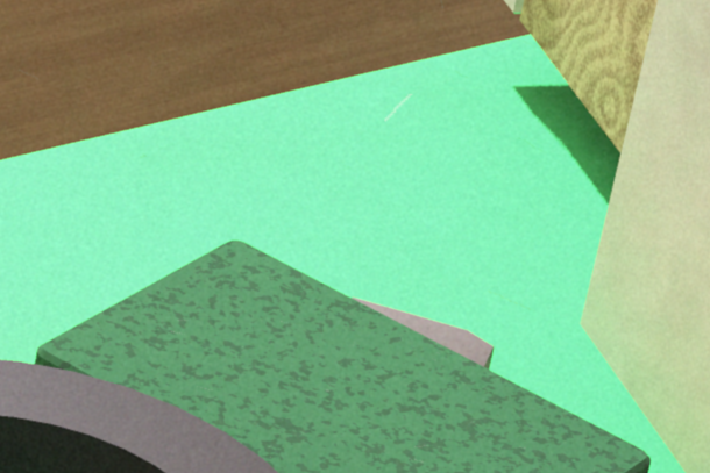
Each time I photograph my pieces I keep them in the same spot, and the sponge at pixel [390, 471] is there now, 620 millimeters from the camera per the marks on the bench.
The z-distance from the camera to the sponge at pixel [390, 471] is 620 millimeters.
